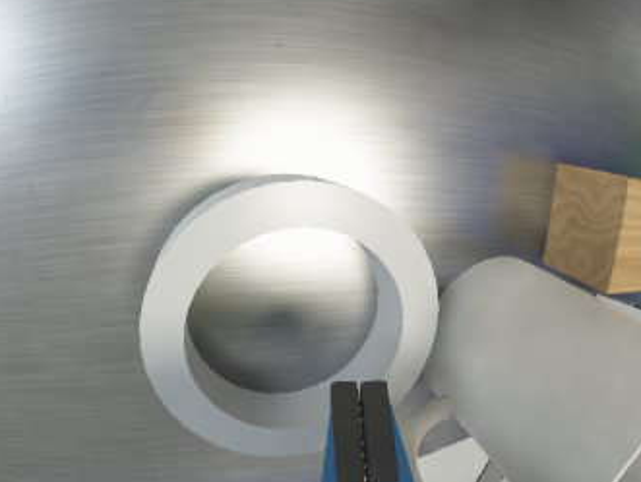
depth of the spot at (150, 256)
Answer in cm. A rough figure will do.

It's roughly 14 cm from the lens.

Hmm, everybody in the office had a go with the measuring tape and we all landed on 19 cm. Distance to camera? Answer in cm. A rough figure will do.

It's 19 cm away.

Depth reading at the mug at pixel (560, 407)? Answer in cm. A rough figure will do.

14 cm from the camera.

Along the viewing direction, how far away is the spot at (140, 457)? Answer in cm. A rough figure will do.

That's 21 cm.

